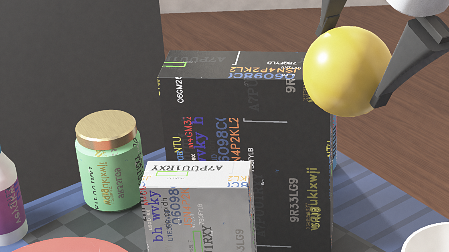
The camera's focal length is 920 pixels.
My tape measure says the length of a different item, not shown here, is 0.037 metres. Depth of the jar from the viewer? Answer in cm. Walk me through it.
Actual size ≈ 11.3 cm
Opposite edges: (103, 110), (117, 211)
Size in the image = sqrt((117 - 103)^2 + (211 - 110)^2) = 102 px
Depth = focal length * actual size / size in the image = 920 * 11.3 / 102 = 101.9 cm
